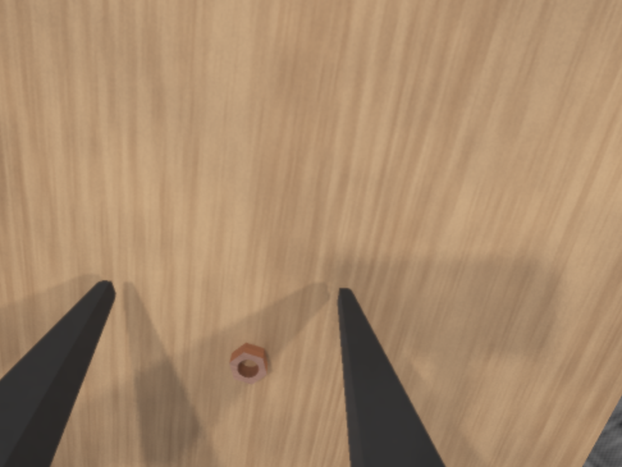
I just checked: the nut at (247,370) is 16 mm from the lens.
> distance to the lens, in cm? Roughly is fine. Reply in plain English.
It looks closer to 16 cm, so I'd double-check that 16 mm.
